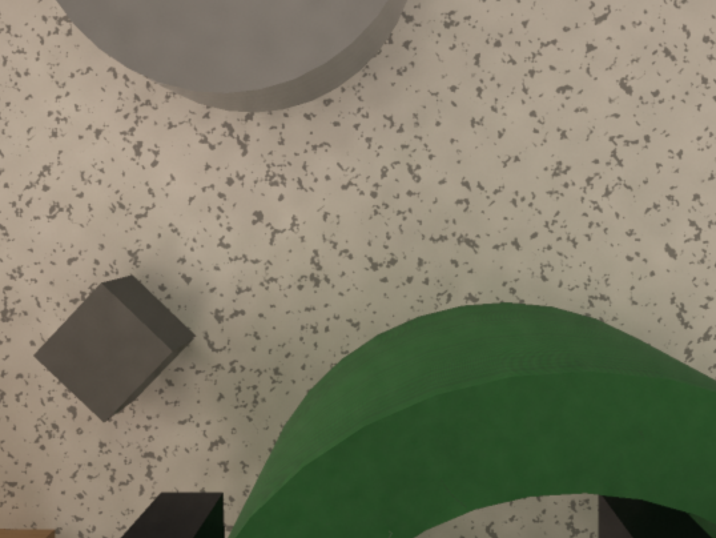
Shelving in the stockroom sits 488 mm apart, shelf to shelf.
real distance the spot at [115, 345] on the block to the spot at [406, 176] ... 65 mm.
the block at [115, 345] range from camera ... 106 mm.
